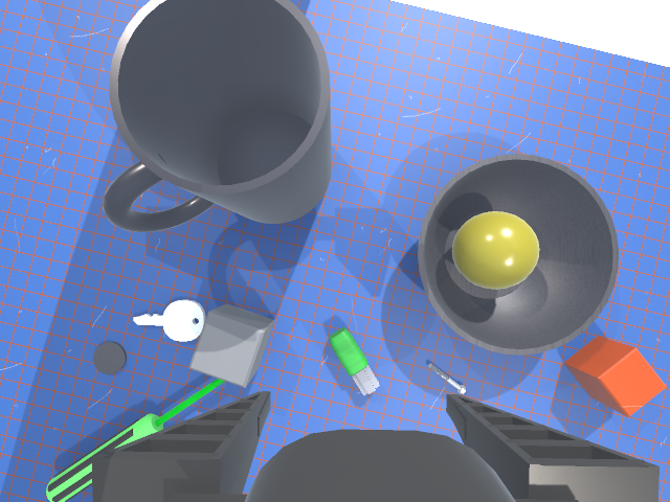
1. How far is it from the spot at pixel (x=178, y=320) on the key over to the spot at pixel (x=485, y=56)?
approx. 25.8 centimetres
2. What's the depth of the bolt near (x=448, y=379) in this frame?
approx. 19.9 centimetres
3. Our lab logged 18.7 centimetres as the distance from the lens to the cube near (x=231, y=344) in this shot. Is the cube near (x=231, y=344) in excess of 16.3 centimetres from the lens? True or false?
true
